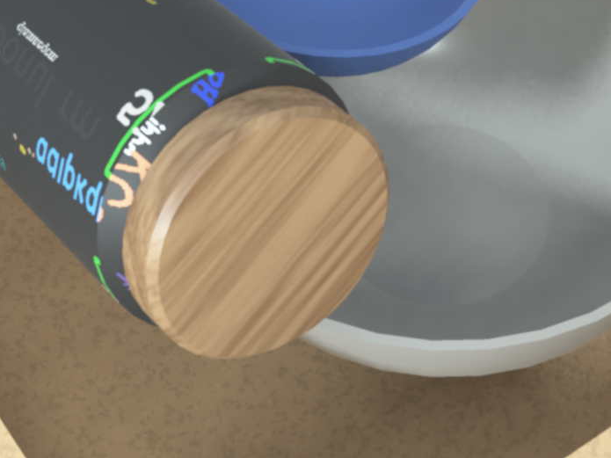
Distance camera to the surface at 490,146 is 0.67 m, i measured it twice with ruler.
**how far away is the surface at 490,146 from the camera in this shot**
0.67 m.

